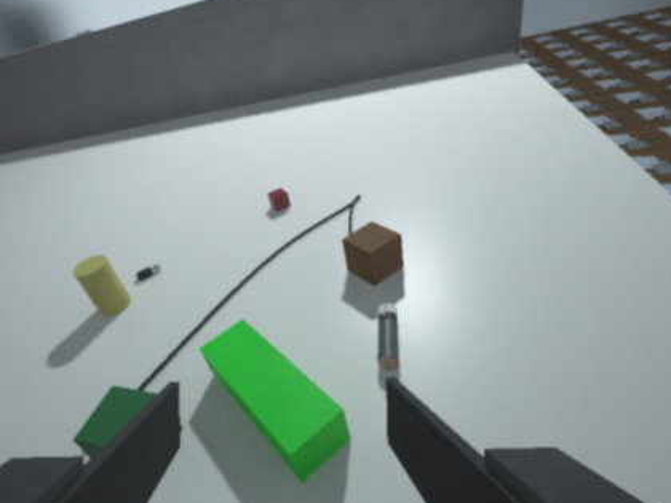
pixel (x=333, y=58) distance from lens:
105.3 cm
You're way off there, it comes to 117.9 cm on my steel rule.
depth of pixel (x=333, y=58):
117.9 cm
